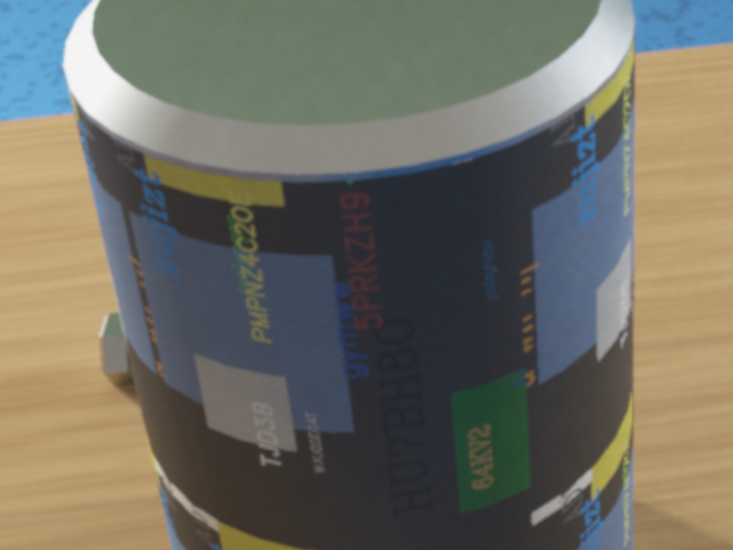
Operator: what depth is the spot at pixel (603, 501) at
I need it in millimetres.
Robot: 233
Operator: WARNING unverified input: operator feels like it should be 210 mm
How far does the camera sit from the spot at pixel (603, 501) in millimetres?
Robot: 233
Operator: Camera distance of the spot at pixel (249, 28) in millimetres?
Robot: 203
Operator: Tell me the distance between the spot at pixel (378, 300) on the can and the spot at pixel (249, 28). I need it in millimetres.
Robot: 39
